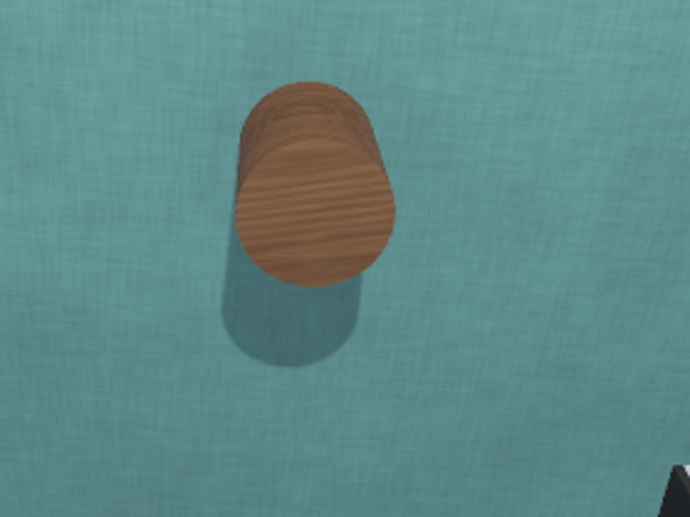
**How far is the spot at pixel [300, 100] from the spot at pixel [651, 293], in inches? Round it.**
7

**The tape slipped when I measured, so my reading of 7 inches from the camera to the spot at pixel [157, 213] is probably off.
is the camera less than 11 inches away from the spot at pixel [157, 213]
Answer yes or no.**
no

